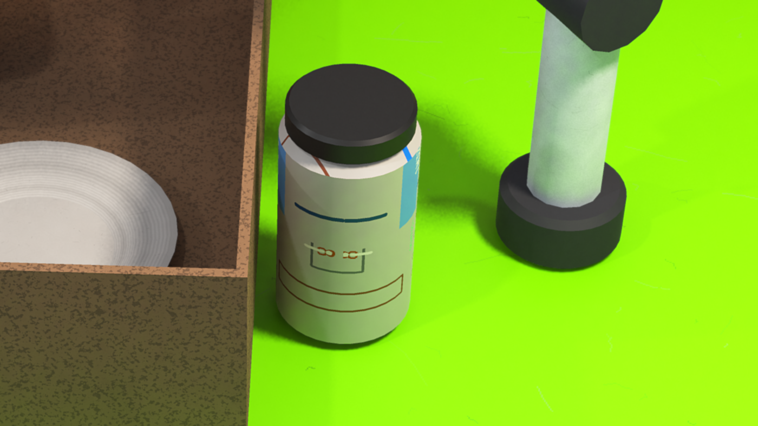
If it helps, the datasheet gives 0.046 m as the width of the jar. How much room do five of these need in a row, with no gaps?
0.23 m
